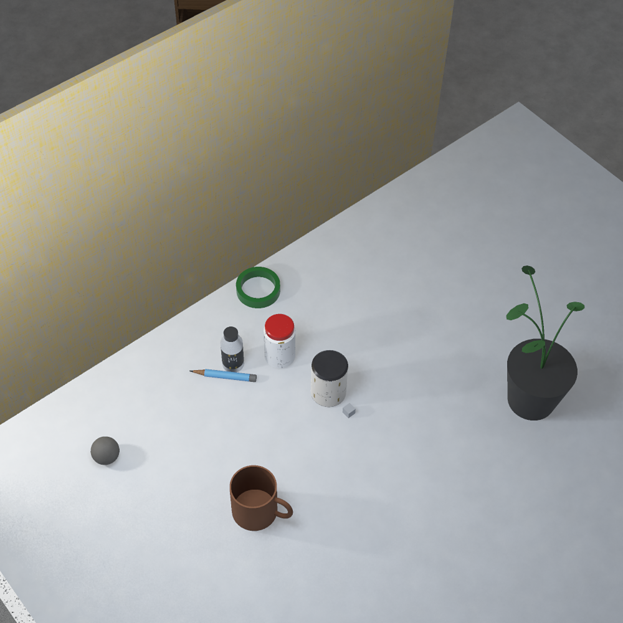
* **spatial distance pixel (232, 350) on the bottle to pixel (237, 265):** 0.75 meters
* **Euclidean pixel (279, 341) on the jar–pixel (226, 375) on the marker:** 0.14 meters
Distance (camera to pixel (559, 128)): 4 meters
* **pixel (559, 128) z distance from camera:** 4 meters
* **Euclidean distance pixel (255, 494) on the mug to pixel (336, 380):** 0.28 meters
